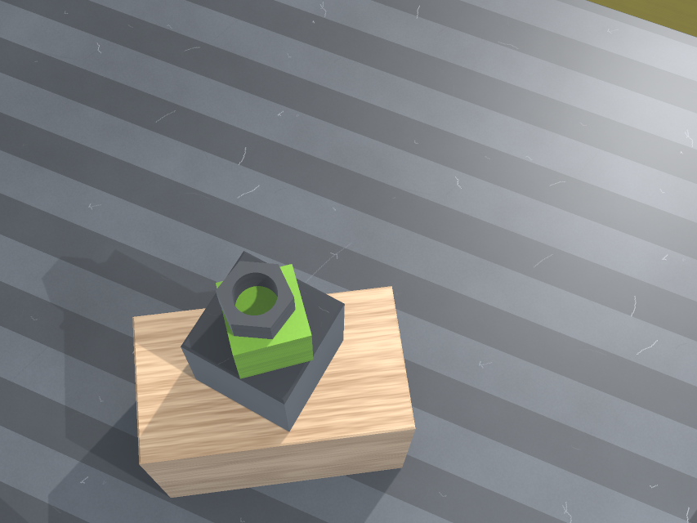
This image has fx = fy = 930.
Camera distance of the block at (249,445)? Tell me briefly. Close to 31.5 centimetres.
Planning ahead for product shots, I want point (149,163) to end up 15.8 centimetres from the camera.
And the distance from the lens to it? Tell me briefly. Roughly 43.6 centimetres.
